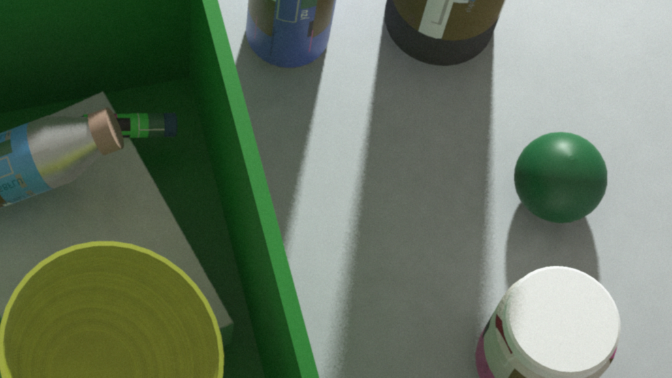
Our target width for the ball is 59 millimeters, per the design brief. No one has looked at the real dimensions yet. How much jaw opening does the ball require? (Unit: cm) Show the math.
Depth ≈ 104.2 cm
Edge pixels: (514, 177), (607, 177)
Size in pixels = 607 - 514 = 93 px
Focal length ≈ 1450 px
True size = depth × size in pixels / focal length = 104.2 × 93 / 1450 = 6.7 cm
